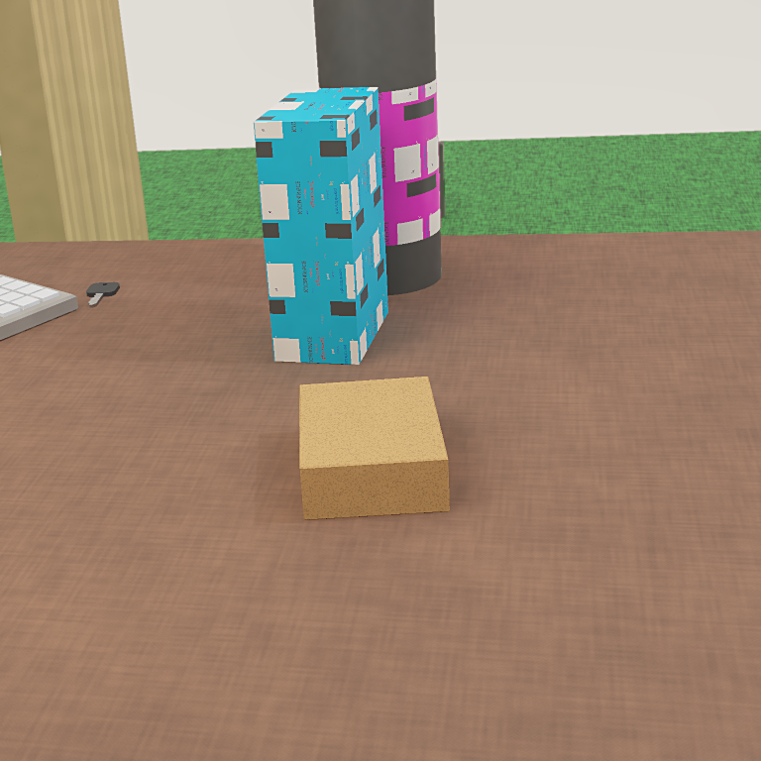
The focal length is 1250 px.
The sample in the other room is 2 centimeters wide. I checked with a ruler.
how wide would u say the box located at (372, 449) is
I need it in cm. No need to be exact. 8
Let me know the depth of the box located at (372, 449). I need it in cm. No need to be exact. 66
